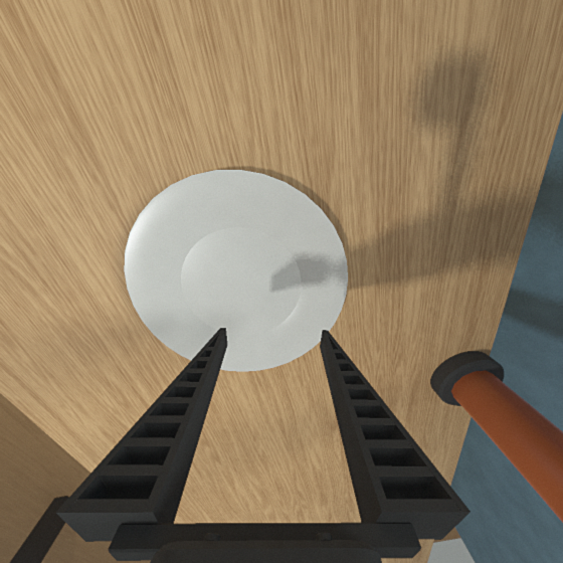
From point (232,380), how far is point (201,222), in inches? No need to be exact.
8 inches
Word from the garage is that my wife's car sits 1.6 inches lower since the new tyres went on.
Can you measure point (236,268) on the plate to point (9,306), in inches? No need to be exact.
10 inches
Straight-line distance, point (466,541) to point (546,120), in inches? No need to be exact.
53 inches
